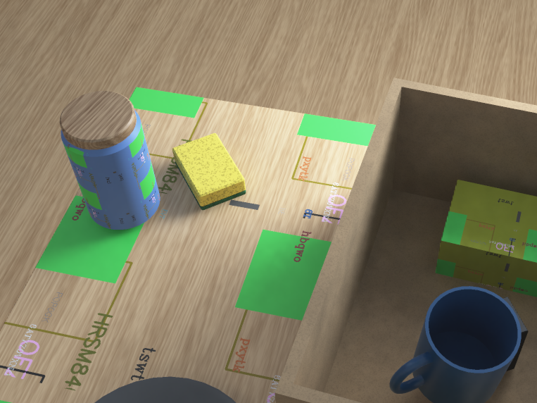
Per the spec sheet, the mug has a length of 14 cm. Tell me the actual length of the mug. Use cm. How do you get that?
True size ≈ 14.0 cm (given)
No estimate is needed, so the answer is 14.0 cm.
